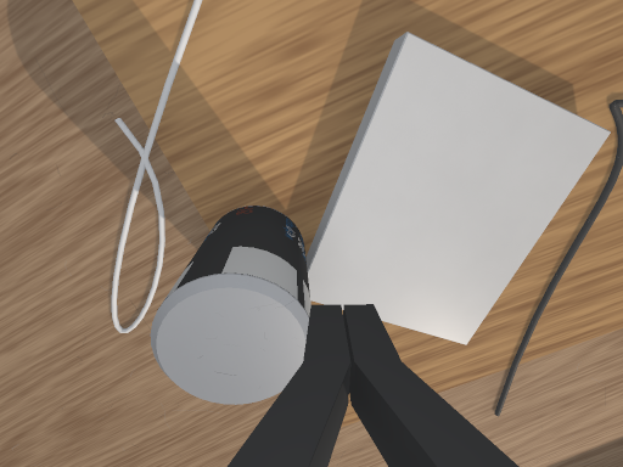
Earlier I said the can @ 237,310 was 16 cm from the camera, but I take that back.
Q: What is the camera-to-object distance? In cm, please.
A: 13 cm
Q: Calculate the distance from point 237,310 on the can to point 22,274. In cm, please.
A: 22 cm
